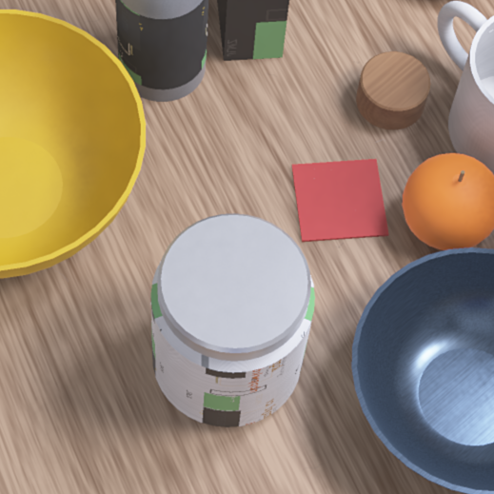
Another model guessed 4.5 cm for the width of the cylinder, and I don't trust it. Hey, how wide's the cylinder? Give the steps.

Distance from the camera ≈ 94.5 cm
Edges: (358, 82), (427, 99)
Size in the image = sqrt((427 - 358)^2 + (99 - 82)^2) = 71 px
Focal length ≈ 1480 px
Real size = distance from the camera * size in the image / focal length = 94.5 * 71 / 1480 = 4.5 cm
